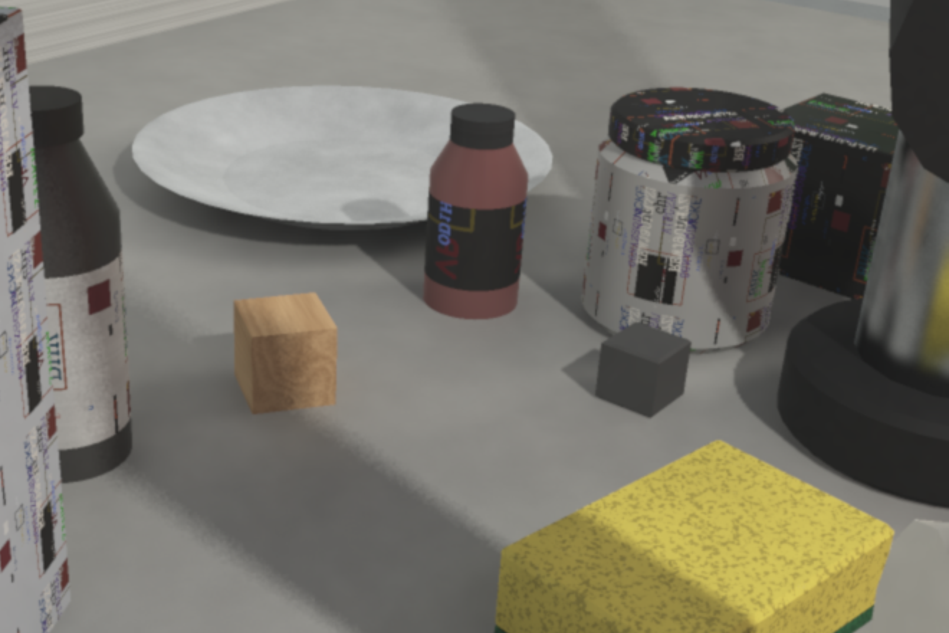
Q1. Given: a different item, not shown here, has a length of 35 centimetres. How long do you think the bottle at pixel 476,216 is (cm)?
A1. ~10.2 centimetres

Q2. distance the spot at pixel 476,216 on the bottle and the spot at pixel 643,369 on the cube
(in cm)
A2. ~11.5 centimetres

